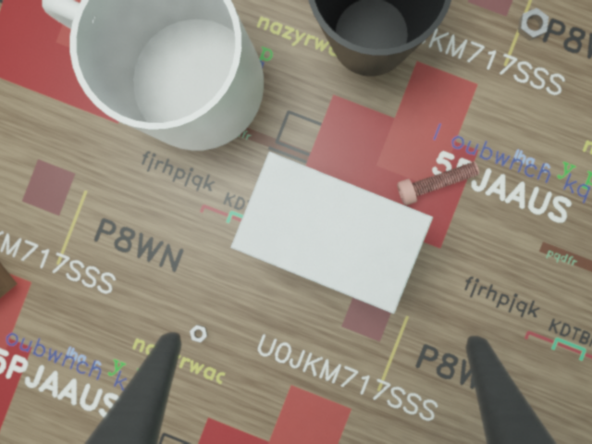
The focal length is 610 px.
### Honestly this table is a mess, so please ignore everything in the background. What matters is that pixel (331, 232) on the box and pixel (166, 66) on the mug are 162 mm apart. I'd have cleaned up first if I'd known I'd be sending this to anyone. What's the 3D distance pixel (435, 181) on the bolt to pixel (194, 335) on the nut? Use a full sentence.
The segment joining pixel (435, 181) on the bolt and pixel (194, 335) on the nut has a length of 169 mm.

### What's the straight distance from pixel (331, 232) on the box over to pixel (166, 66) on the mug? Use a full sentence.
The direct distance between pixel (331, 232) on the box and pixel (166, 66) on the mug works out to 162 mm.

